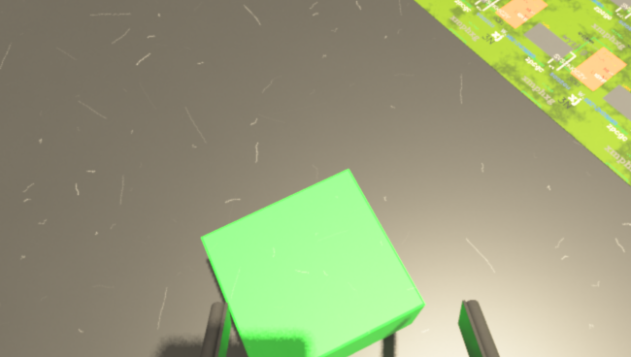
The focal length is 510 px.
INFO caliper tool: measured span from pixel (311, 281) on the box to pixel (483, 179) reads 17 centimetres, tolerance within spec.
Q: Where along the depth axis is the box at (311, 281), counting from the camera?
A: 28.3 centimetres
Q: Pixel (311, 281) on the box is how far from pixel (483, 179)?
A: 17 centimetres
